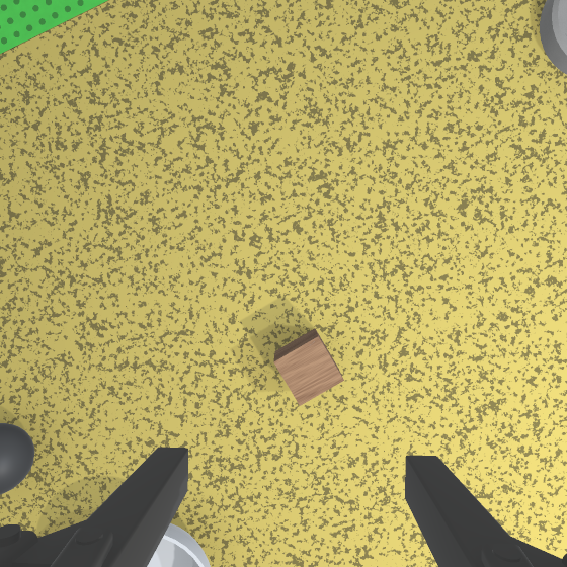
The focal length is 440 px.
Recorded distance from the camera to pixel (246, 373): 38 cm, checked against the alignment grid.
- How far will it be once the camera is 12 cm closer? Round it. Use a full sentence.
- That would be 26 cm.
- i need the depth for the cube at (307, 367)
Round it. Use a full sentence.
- The camera is separated from the cube at (307, 367) by 34 cm.
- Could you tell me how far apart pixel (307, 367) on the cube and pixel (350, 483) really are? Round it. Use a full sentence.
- Between pixel (307, 367) on the cube and pixel (350, 483), the distance is 13 cm.
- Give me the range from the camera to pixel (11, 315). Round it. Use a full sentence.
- Measured from the camera, pixel (11, 315) is 38 cm away.
